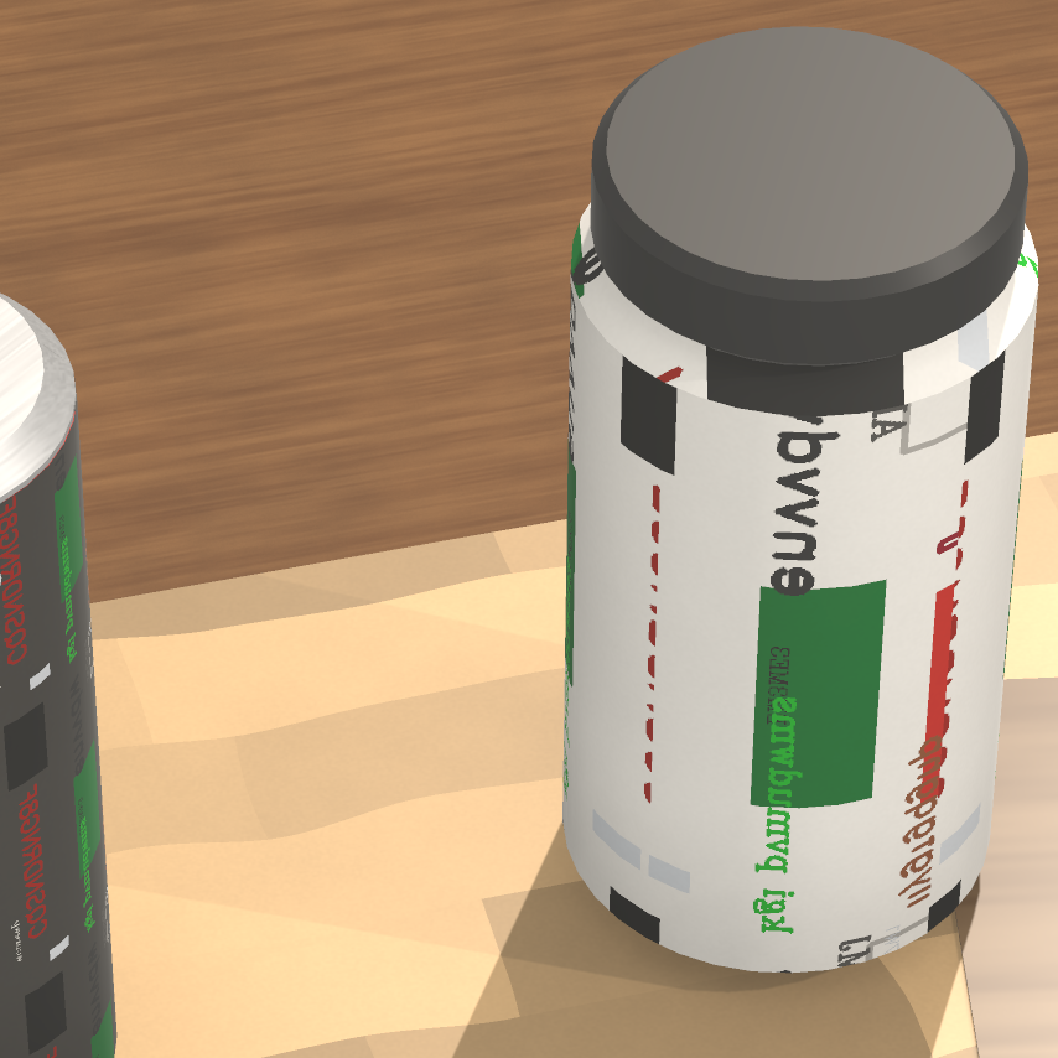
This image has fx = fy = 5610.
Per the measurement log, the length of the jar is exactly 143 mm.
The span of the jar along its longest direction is 143 mm.
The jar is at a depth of 771 mm.
